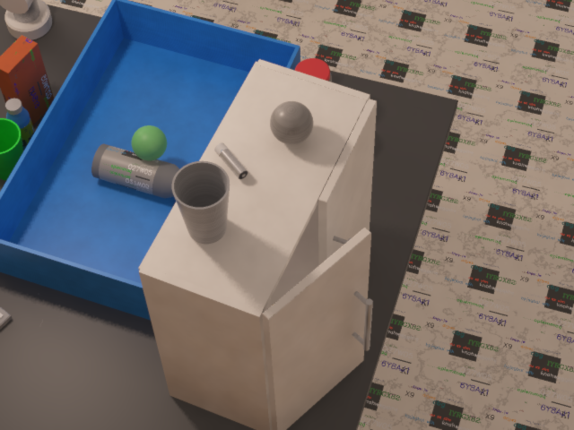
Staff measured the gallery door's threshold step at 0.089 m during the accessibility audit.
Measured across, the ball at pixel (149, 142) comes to 0.06 m.
